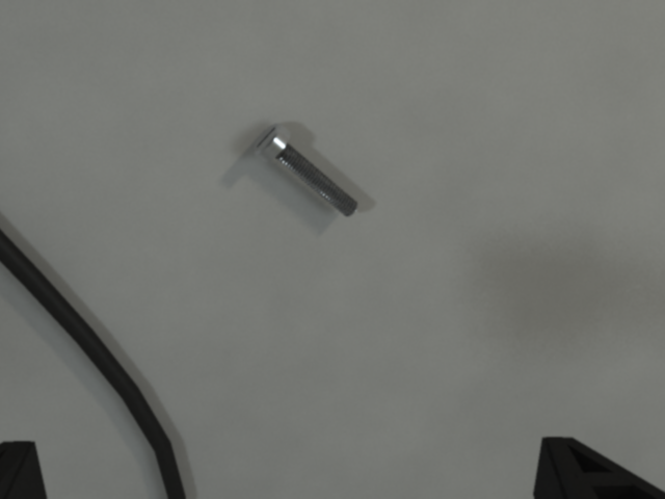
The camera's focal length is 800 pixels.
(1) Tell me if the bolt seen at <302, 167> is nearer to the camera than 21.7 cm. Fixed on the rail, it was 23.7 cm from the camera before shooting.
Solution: no
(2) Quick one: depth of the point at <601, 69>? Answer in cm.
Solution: The depth is 25 cm.
